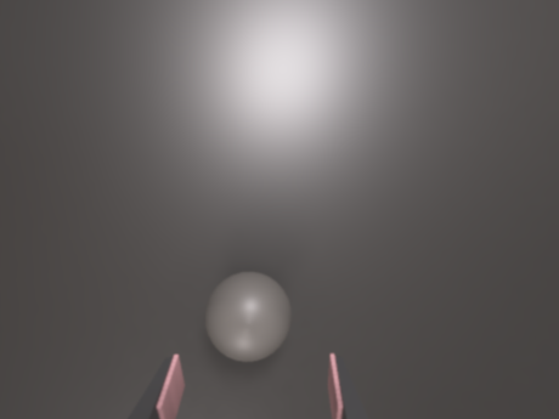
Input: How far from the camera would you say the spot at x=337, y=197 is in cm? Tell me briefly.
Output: 26.8 cm, roughly.
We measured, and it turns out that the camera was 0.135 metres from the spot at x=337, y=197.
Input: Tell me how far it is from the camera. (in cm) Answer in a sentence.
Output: It's 13.5 cm away.
